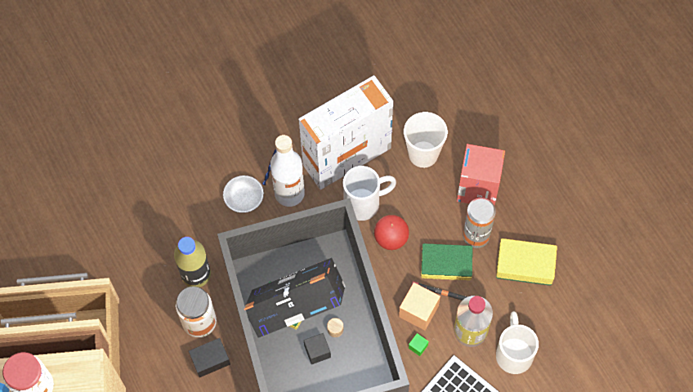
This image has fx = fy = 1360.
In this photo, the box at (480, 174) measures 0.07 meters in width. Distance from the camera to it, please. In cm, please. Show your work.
Real size ≈ 7.0 cm, as given
Endpoints: (462, 172), (499, 179)
Size in the image = sqrt((499 - 462)^2 + (179 - 172)^2) = 38 px
Distance from the camera = focal length * real size / size in the image = 1360 * 7.0 / 38 = 250.5 cm
